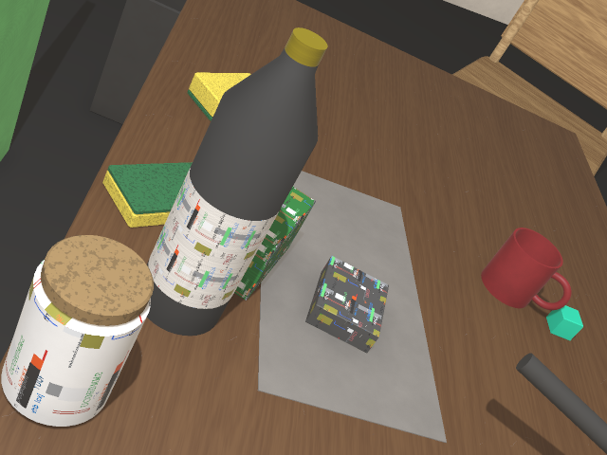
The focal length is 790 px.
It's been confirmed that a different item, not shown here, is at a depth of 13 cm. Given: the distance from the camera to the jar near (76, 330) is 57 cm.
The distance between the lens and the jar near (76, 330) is 57 cm.
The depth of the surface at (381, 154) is 124.1 cm.
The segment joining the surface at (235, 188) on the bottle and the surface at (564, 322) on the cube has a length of 58.5 cm.
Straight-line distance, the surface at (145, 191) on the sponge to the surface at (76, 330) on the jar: 32.8 cm.
